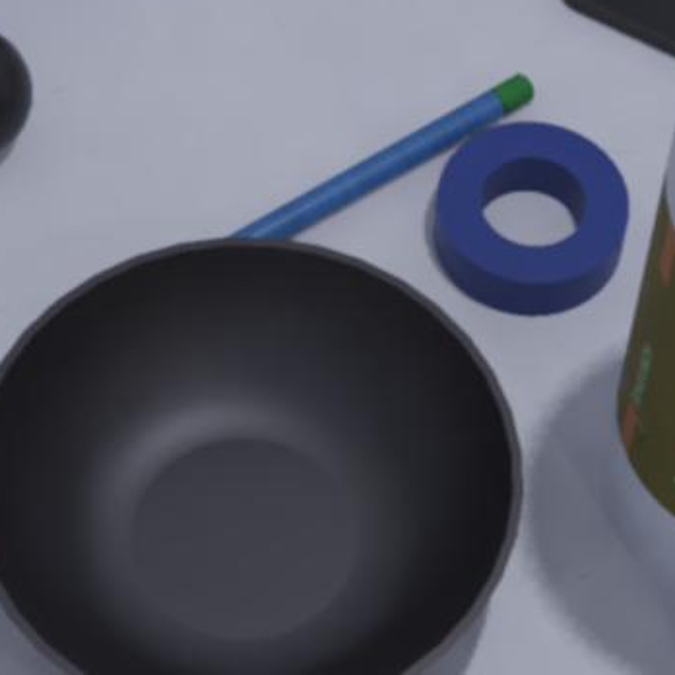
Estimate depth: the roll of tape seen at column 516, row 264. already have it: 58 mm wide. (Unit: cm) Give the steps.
Actual span = 5.8 cm (as stated)
Endpoints: (435, 207), (625, 230)
Span in the image = √((625 − 435)² + (230 − 207)²) = 191 px
Focal length ≈ 3310 px
Depth = focal length × actual span / span in the image = 3310 × 5.8 / 191 = 100.5 cm
